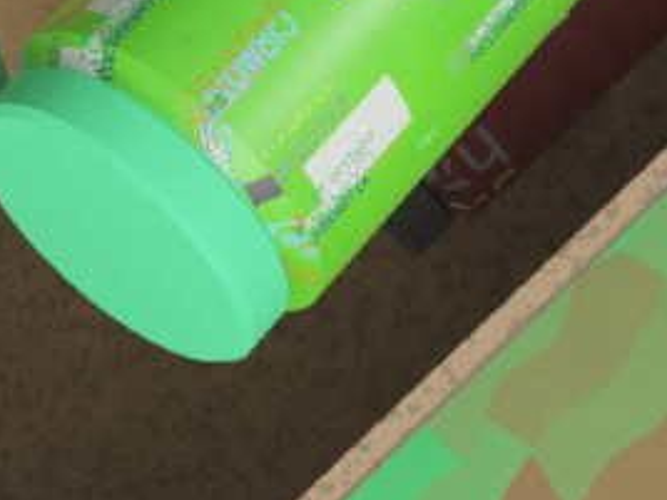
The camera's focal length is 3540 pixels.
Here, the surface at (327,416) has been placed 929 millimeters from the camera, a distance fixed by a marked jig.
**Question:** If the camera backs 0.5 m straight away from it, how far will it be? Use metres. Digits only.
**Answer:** 1.429

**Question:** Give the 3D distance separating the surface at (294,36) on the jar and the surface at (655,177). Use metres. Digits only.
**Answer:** 0.078

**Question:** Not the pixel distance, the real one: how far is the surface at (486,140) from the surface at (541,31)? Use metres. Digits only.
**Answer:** 0.124

